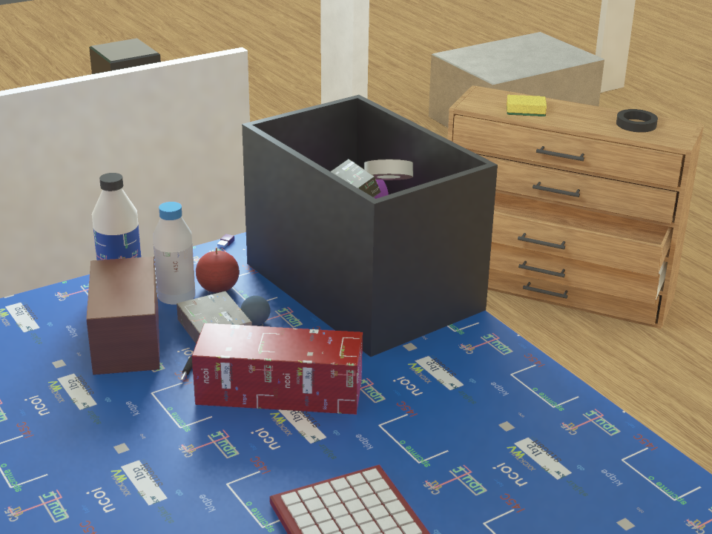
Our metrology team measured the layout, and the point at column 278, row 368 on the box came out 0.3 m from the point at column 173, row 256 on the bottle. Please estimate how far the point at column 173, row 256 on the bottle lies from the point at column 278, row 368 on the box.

The answer is 0.3 m.

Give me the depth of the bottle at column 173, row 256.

The camera is 1.64 m from the bottle at column 173, row 256.

